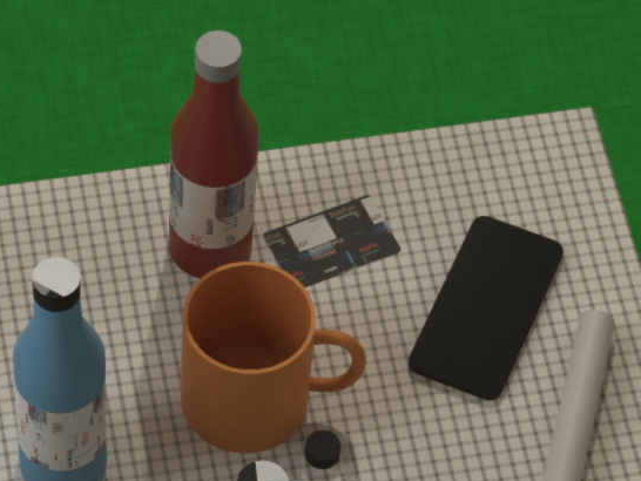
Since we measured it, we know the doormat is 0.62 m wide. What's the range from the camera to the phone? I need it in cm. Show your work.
Real size ≈ 6.9 cm
Endpoints: (441, 287), (530, 327)
Size in the image = √((530 - 441)² + (327 - 287)²) = 98 px
Focal length ≈ 3010 px
Distance = focal length · real size / size in the image = 3010 · 6.9 / 98 = 211.9 cm
